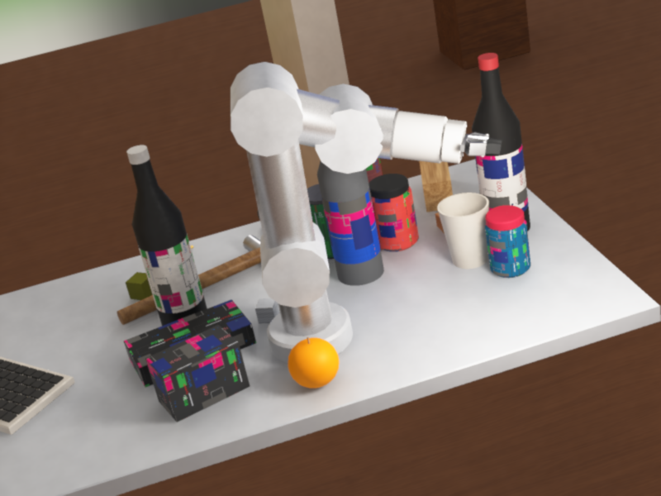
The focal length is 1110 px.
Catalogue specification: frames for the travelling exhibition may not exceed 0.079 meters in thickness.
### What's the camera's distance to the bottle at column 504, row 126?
Approx. 1.72 meters.

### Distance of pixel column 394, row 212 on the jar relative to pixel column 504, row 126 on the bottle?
Approx. 0.22 meters.

